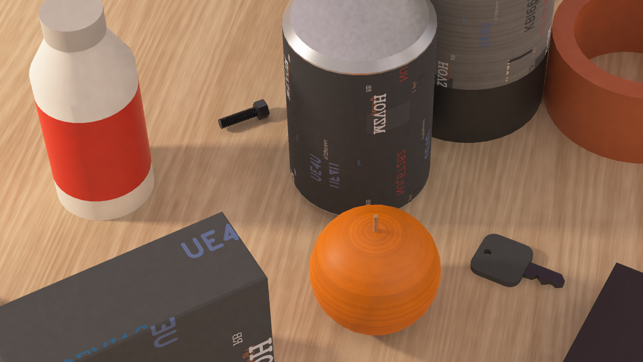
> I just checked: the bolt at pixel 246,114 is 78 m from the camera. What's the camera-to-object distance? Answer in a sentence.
It looks closer to 77.9 cm, so I'd double-check that 78 m.
